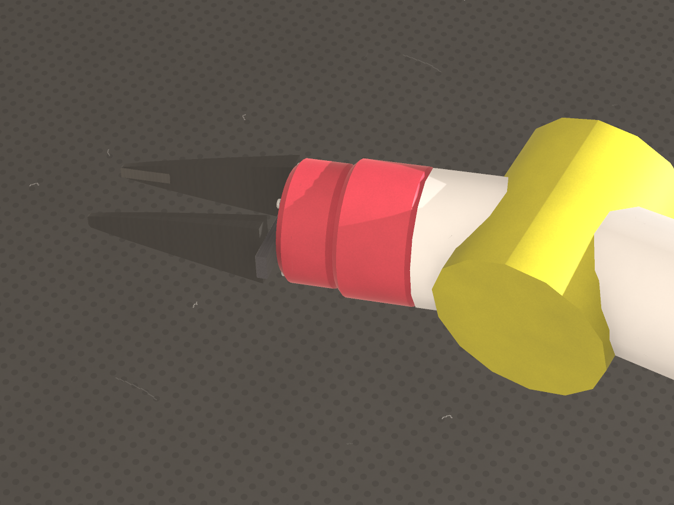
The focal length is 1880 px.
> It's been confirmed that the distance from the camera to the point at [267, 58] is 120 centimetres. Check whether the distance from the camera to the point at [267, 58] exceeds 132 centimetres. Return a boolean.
False
